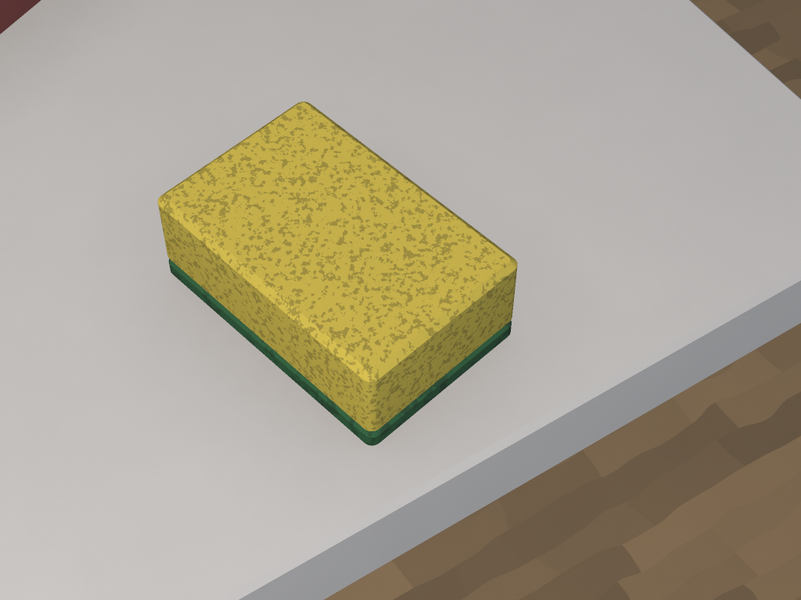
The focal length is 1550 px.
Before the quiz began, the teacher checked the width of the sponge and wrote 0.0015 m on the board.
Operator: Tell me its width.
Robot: I think there's been a mix-up: it looks like 0.06 m, not 0.0015 m.
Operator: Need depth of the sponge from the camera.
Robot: 0.41 m
